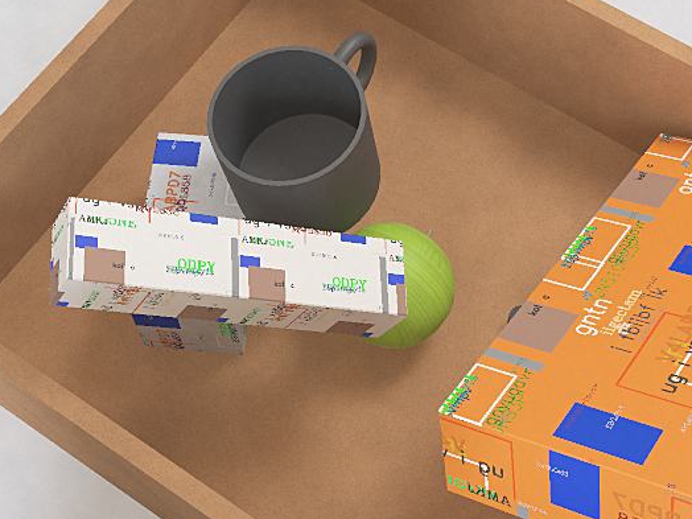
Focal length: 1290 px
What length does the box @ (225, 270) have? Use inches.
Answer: approx. 7.6 inches
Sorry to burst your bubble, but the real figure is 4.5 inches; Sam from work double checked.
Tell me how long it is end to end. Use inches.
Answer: 4.5 inches
